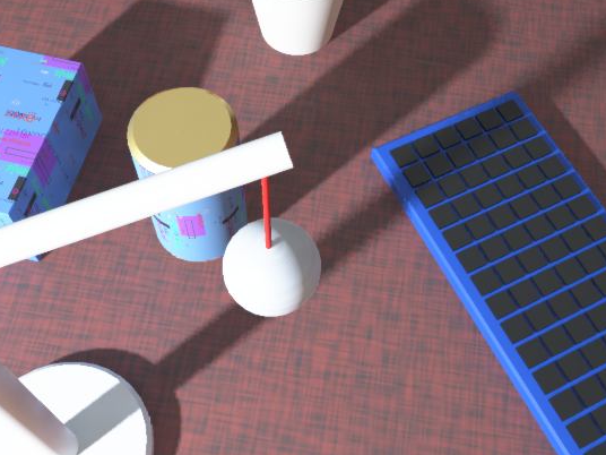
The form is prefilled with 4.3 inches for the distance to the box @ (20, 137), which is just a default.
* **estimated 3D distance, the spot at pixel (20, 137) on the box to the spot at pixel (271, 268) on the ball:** 11 inches
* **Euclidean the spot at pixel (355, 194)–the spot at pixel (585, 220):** 6.6 inches
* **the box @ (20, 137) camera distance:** 20.8 inches
